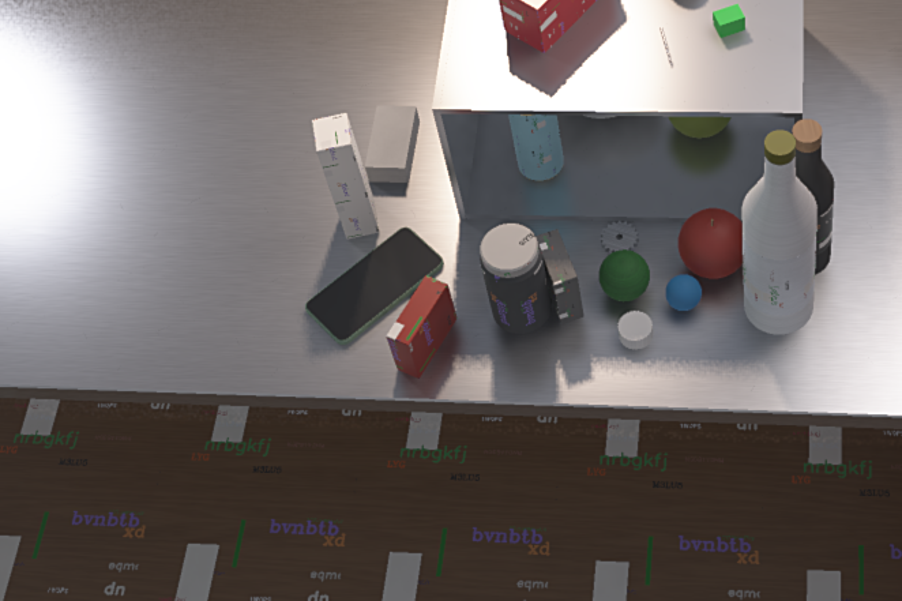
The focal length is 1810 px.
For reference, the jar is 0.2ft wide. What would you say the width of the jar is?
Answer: 0.2ft
